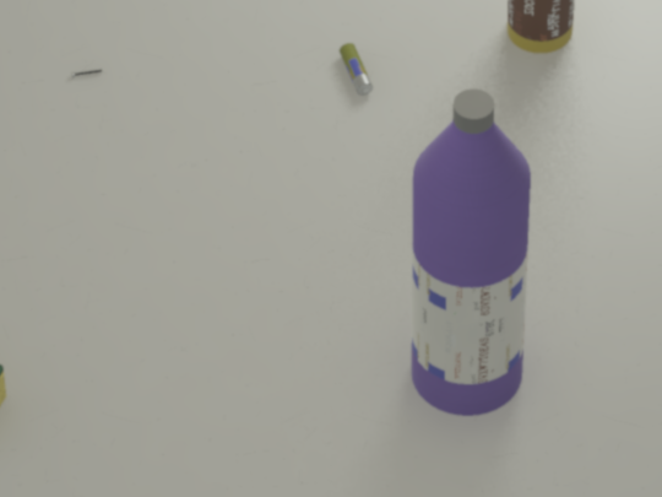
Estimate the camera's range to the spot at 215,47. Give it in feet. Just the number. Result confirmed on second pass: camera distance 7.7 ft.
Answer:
7.7
